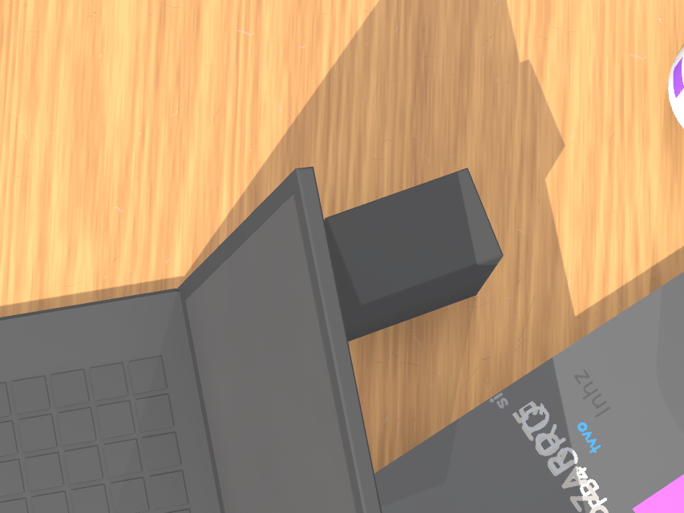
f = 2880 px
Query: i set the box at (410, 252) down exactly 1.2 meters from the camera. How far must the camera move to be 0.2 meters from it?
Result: Going by the figure you gave, it's 1 meter.
